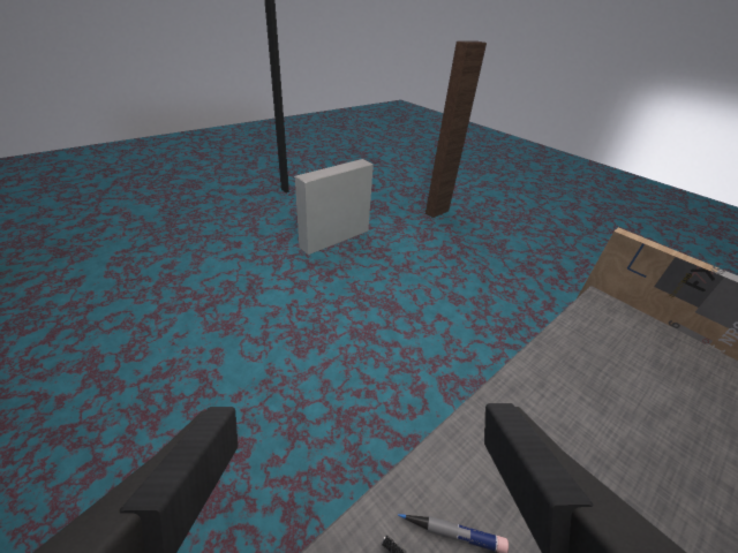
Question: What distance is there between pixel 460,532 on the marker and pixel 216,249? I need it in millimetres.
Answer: 2245mm

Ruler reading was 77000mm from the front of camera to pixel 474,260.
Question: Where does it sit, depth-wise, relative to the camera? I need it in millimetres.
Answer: I think there's been a mix-up: it looks like 2371mm, not 77000mm.

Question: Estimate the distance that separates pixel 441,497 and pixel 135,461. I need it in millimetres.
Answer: 1328mm

